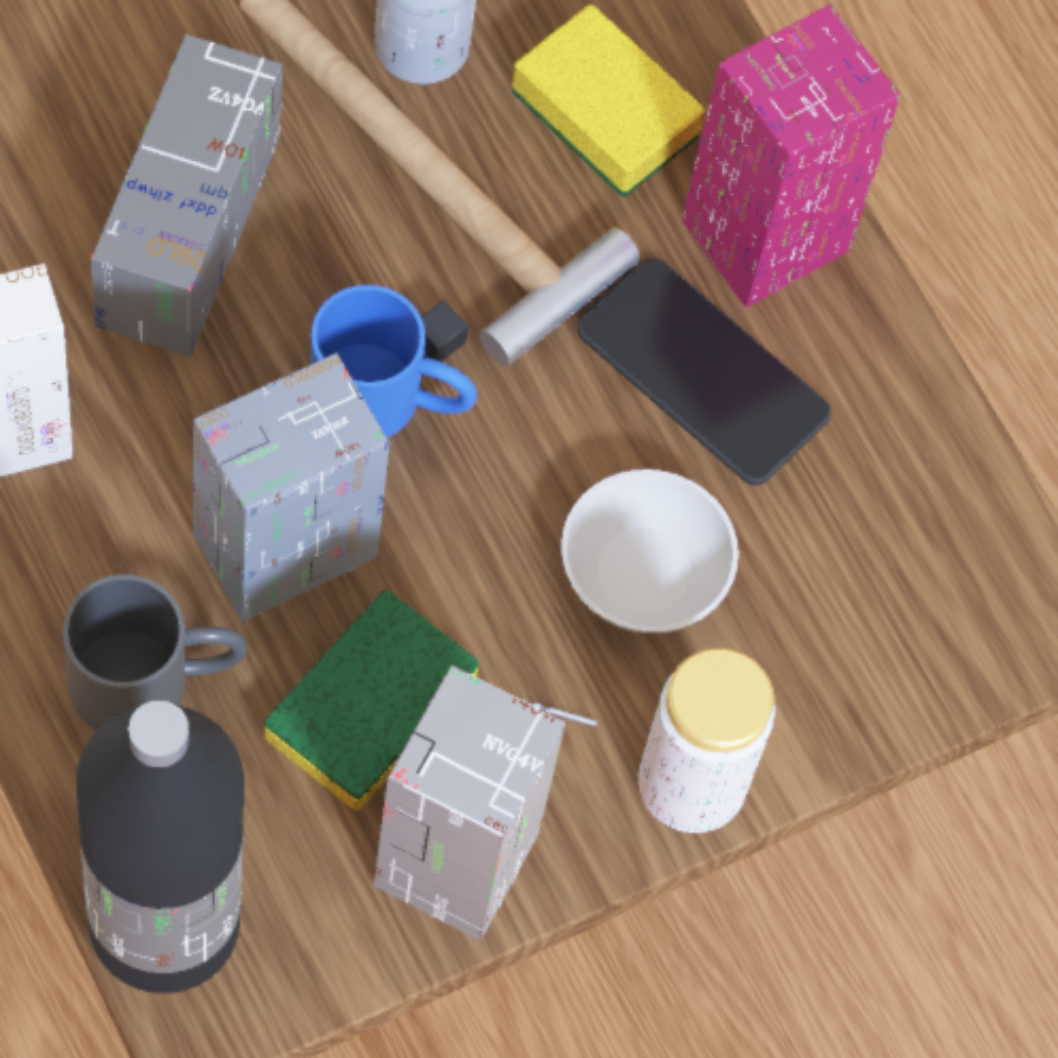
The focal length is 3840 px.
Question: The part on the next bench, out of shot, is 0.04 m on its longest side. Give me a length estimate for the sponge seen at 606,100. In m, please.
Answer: ~0.11 m

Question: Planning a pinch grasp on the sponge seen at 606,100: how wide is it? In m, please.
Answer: ~0.07 m

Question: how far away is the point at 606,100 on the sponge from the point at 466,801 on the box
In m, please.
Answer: ~0.55 m

